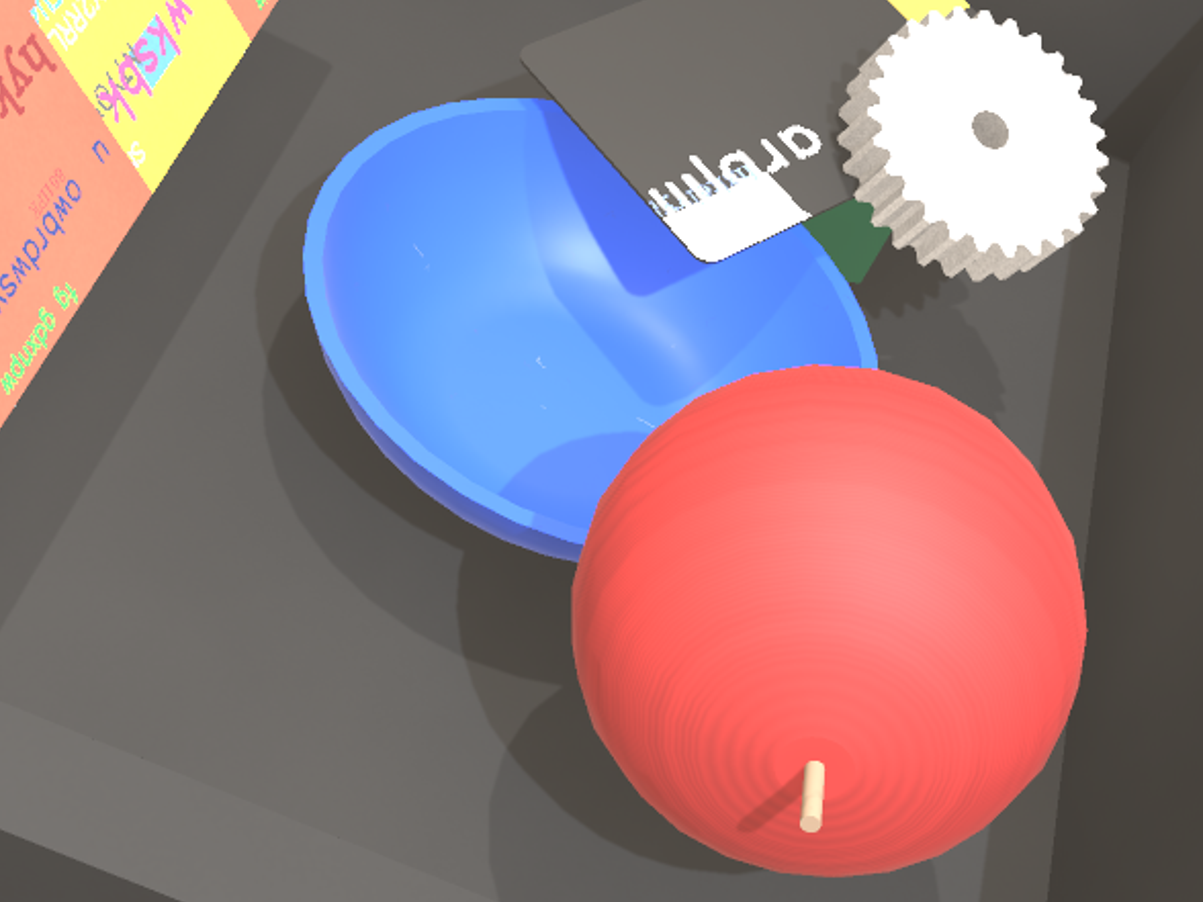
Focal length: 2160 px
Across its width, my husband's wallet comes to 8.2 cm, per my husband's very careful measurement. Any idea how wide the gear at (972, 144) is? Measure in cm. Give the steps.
Depth ≈ 36.5 cm
Opposite edges: (877, 51), (1067, 240)
Apparent span = sqrt((1067 - 877)^2 + (240 - 51)^2) = 268 px
True span = depth * apparent span / focal length = 36.5 * 268 / 2160 = 4.5 cm
